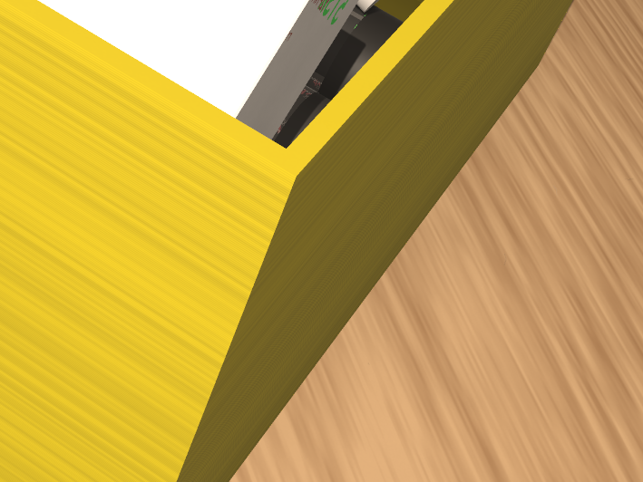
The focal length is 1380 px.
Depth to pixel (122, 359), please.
37.1 centimeters
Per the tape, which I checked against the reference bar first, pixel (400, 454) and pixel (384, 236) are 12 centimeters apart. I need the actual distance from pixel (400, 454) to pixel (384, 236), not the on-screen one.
12 centimeters
